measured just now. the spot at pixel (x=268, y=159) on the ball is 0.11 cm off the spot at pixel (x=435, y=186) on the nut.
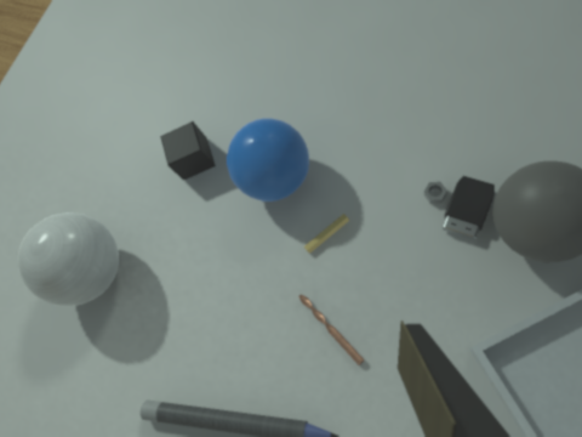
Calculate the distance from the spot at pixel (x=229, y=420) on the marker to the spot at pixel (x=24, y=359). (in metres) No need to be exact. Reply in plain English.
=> Roughly 0.18 m in a straight line.
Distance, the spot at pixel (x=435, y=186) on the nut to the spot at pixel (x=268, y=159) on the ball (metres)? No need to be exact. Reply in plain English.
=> It looks closer to 0.11 m, so I'd double-check that 0.11 cm.
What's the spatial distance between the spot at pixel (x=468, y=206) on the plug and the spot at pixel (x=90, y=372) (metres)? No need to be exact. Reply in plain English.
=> 0.29 m
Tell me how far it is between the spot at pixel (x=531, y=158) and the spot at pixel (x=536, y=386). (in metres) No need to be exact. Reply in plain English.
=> I get 0.14 m.
